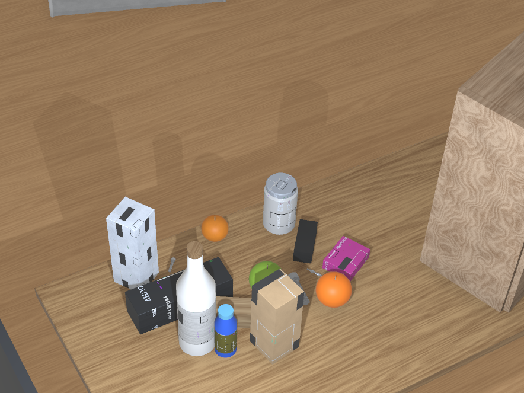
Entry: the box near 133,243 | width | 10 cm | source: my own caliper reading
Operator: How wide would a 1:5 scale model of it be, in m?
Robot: 0.02
